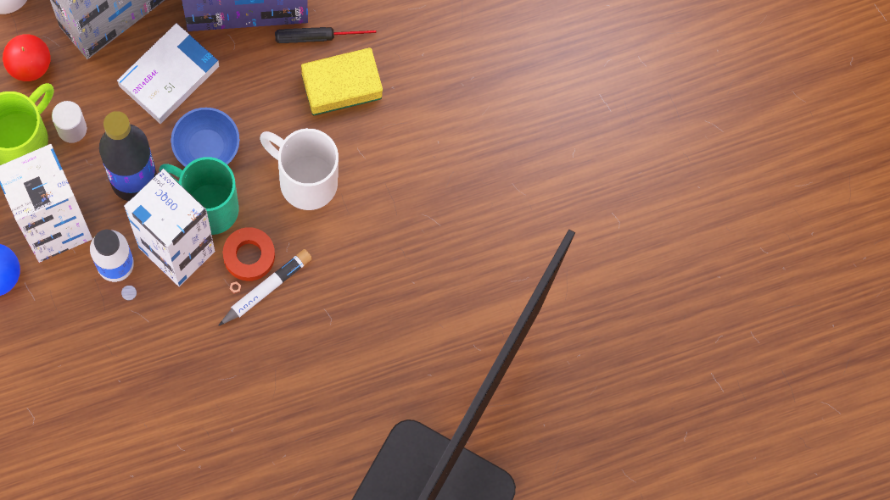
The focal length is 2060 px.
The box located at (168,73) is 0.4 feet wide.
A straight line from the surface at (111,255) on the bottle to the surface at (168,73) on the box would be 1 foot long.
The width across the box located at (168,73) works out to 0.4 feet.
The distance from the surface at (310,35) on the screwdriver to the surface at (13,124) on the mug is 1.4 feet.
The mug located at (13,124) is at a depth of 9.6 feet.
